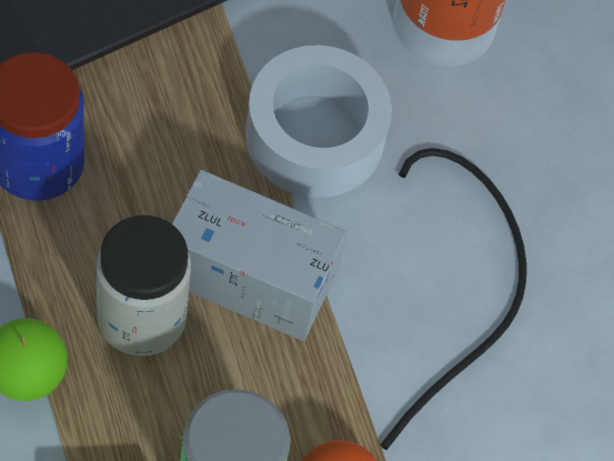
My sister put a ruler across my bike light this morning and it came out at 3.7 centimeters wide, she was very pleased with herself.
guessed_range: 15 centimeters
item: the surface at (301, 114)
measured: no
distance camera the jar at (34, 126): About 143 centimeters.
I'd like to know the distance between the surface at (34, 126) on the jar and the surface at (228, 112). About 20 centimeters.
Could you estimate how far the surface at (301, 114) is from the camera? About 159 centimeters.
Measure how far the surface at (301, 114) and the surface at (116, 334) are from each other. About 26 centimeters.
